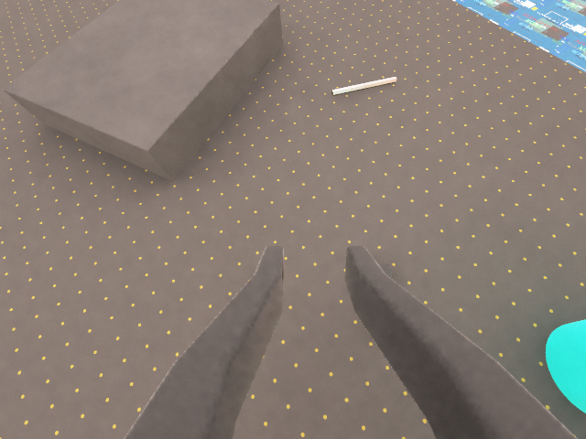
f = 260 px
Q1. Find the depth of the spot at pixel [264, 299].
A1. 8.9cm

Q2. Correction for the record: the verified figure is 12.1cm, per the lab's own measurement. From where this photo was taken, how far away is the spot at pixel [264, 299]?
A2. 12.1cm

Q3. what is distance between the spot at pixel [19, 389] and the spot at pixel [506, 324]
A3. 47.3cm

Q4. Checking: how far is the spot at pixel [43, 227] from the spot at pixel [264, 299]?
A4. 36.3cm

